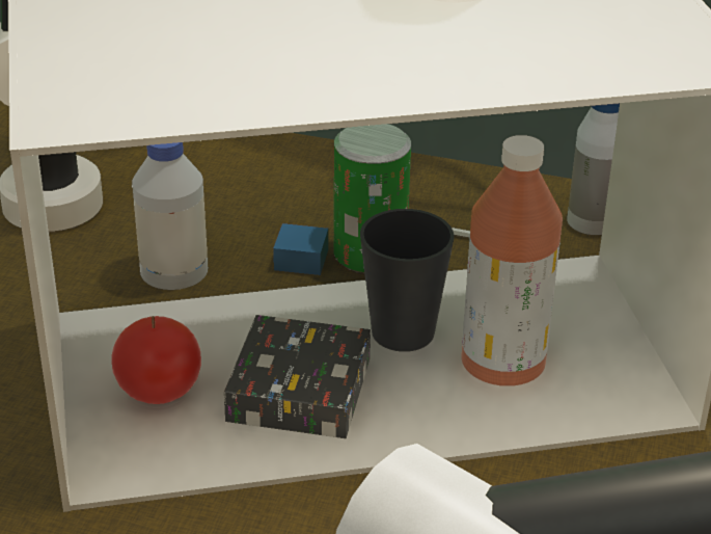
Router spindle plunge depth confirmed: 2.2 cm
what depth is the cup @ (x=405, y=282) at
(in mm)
1130 mm

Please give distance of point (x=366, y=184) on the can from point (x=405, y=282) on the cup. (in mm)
125 mm

